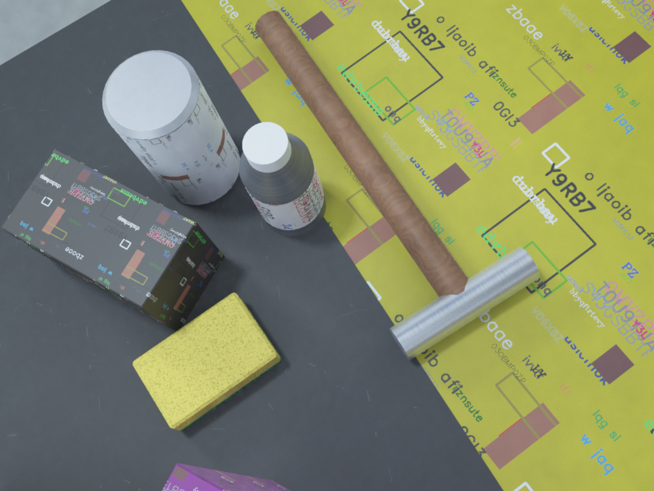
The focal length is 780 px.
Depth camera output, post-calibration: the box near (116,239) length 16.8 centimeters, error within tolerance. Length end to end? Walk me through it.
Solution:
Real span ≈ 16.8 cm (as stated)
There's nothing to calculate: the length is 16.8 cm.
